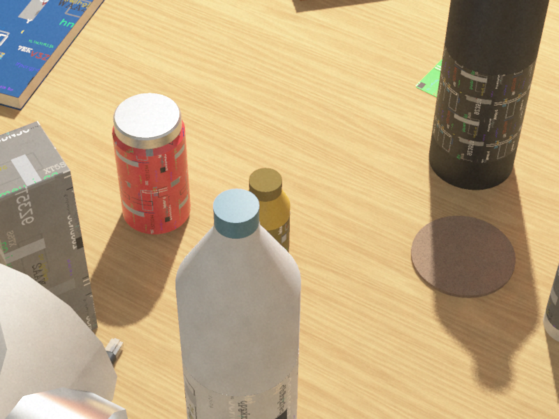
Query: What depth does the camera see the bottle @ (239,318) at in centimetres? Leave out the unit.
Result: 80.2
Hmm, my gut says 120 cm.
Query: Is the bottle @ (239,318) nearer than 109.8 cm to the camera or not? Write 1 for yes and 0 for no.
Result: 1
